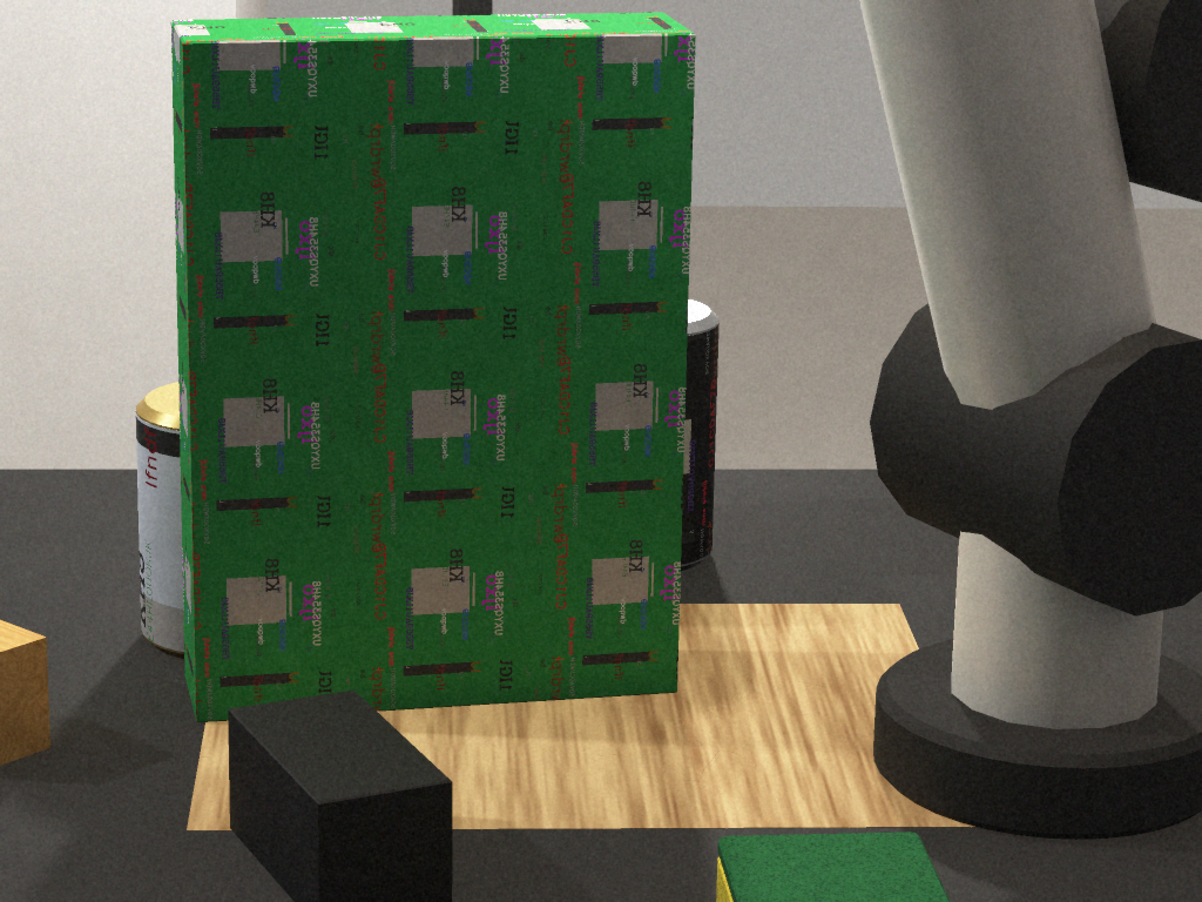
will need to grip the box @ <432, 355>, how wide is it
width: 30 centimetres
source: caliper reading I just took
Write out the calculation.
True size: about 30.0 cm (from the question)
There's nothing to calculate: the width is 30.0 cm.
